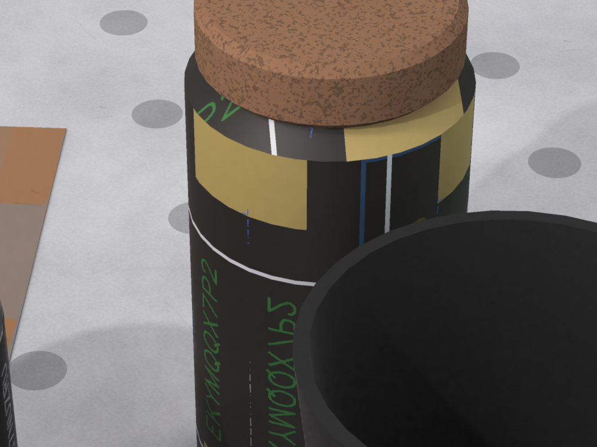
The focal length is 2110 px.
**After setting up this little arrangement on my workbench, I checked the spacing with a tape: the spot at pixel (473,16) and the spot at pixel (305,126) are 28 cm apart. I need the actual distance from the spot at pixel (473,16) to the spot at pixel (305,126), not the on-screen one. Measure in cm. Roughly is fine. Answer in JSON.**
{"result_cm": 28}

